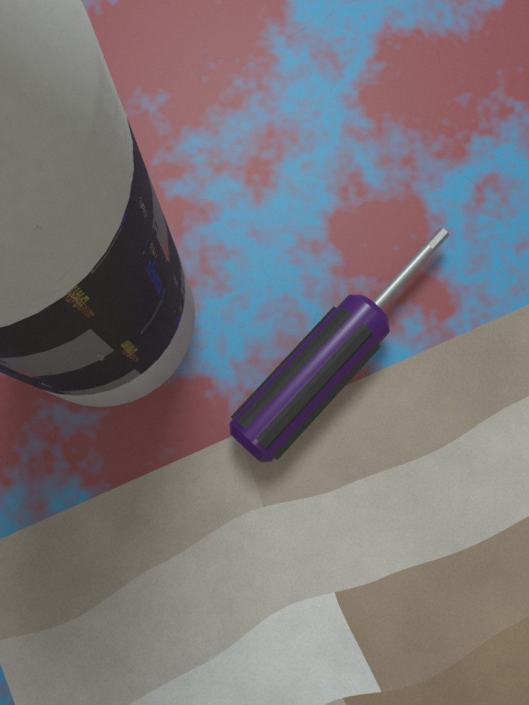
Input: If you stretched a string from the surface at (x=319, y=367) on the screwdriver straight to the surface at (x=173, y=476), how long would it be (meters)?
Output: 0.074
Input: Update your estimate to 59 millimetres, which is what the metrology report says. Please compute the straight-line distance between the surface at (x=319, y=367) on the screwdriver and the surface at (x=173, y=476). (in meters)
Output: 0.059
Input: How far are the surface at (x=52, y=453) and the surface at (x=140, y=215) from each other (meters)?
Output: 0.124
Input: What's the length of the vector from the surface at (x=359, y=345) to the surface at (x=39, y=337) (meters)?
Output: 0.114
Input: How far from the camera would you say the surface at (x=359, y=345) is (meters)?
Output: 0.231
